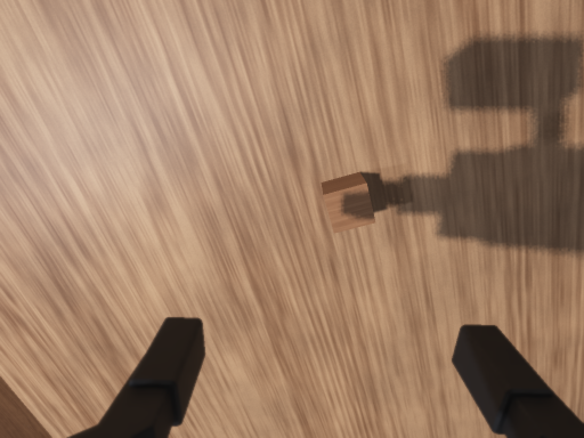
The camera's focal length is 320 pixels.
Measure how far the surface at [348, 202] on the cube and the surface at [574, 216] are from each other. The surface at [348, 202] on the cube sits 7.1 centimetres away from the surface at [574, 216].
7.1 centimetres.

